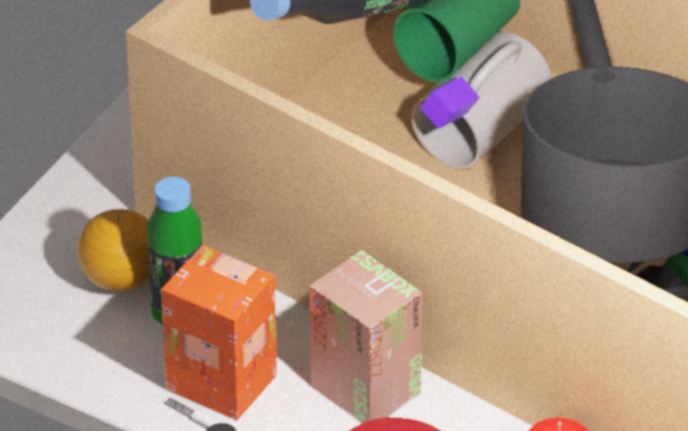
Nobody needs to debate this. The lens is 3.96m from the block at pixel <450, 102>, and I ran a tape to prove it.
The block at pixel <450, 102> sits 3.96m from the camera.
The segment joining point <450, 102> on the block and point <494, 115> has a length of 0.07m.
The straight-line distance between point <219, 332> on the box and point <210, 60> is 0.32m.
